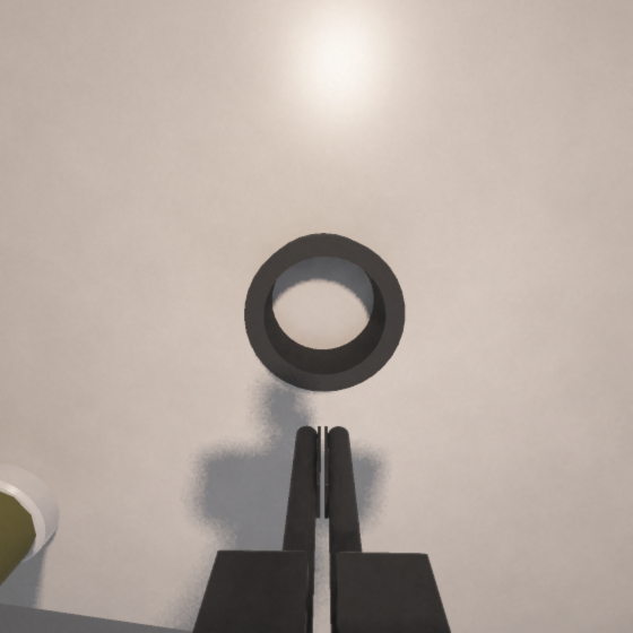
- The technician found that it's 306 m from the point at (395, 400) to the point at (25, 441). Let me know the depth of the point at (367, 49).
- approximately 231 millimeters
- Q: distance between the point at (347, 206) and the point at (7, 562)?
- approximately 364 millimeters
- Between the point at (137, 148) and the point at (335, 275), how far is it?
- approximately 159 millimeters
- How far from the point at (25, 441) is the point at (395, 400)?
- Roughly 306 millimeters. The 306 m figure must have the wrong number or unit.
